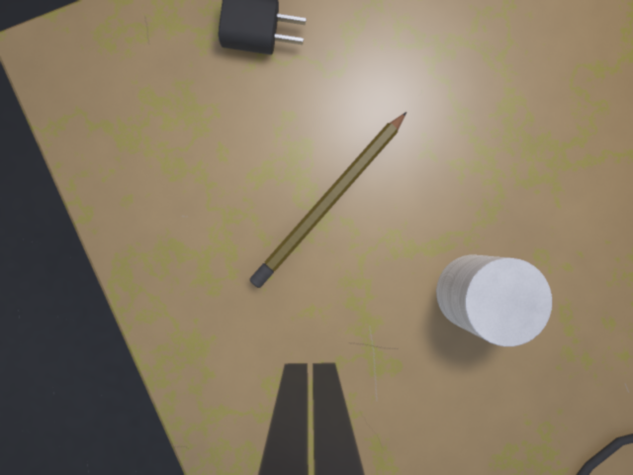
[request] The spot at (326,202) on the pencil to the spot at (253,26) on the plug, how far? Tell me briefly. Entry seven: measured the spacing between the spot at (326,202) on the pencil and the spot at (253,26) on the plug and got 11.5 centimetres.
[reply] Straight line: 11.5 centimetres.
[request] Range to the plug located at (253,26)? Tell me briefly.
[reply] 29.5 centimetres from the camera.
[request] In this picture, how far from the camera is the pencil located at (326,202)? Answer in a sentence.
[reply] The depth is 31 centimetres.
